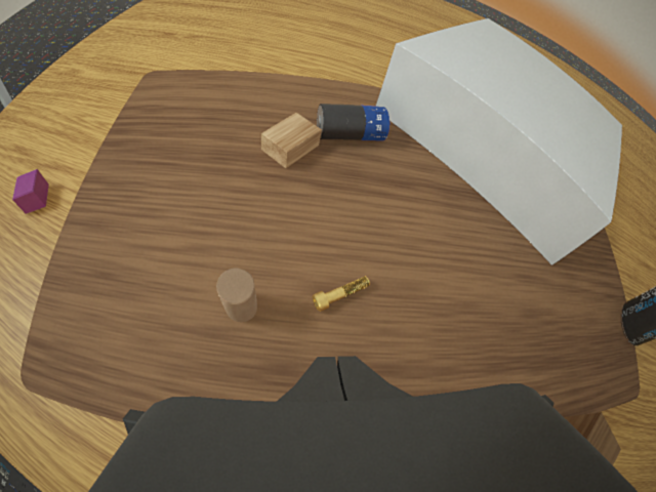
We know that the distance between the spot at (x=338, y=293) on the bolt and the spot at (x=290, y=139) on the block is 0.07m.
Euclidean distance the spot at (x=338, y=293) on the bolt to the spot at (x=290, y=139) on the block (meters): 0.07
